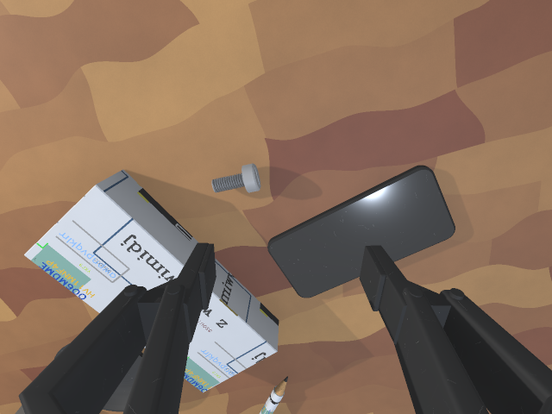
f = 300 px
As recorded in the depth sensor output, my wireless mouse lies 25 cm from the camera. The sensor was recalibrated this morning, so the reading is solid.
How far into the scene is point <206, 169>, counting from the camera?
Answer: 25 cm
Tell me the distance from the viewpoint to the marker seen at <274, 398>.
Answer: 35 cm
